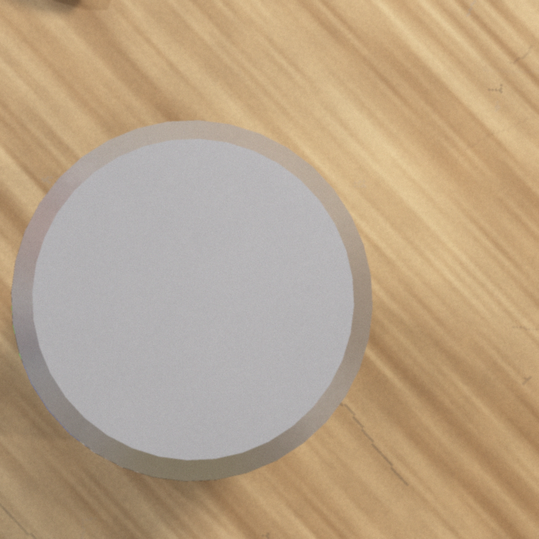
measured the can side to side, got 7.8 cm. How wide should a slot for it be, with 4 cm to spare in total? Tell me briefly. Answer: Going by the figure you gave, it's 11.8 cm.
